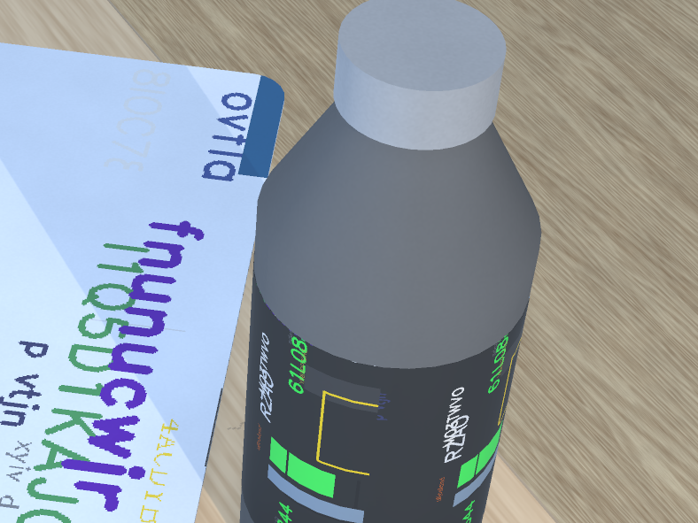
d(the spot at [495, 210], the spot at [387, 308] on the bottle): 2.7 cm
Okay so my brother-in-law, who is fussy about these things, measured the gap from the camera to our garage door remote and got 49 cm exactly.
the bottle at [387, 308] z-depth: 30.3 cm
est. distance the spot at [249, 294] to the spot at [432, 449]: 12.2 cm
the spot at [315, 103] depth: 196.2 cm
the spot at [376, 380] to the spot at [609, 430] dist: 133.3 cm
